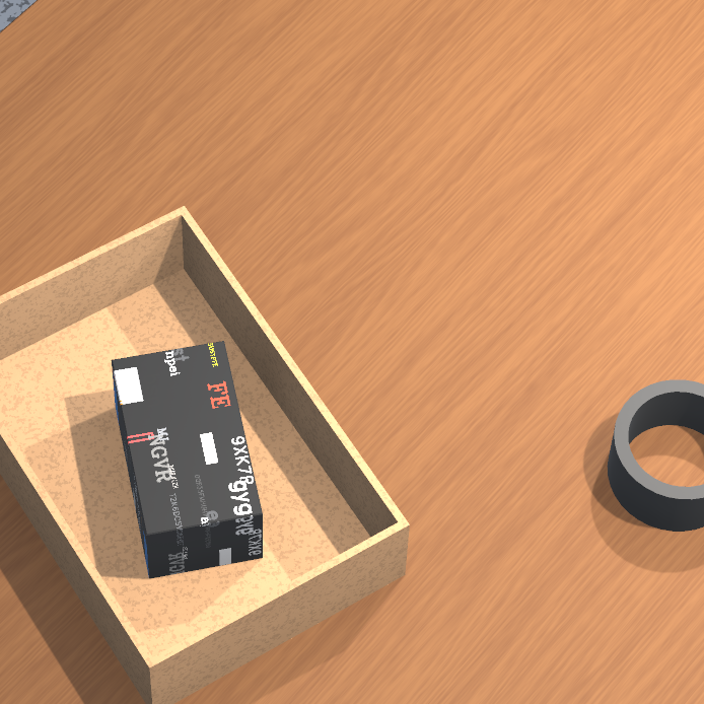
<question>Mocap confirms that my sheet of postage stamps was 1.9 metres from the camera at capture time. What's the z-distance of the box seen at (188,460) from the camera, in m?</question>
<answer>1.98 metres.</answer>
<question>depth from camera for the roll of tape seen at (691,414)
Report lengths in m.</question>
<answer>2.08 metres.</answer>
